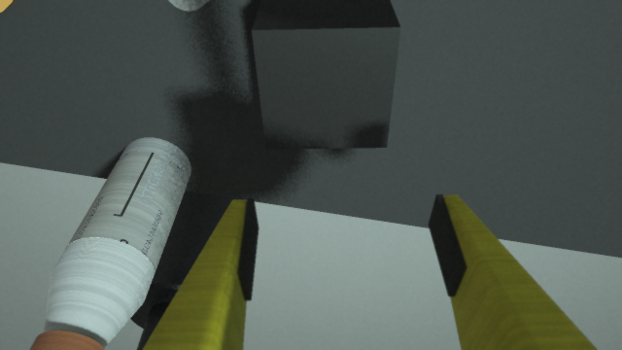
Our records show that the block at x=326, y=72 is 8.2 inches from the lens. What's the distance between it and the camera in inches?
8.2
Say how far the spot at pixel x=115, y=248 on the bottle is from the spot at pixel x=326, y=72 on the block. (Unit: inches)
6.3
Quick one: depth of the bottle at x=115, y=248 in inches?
9.5
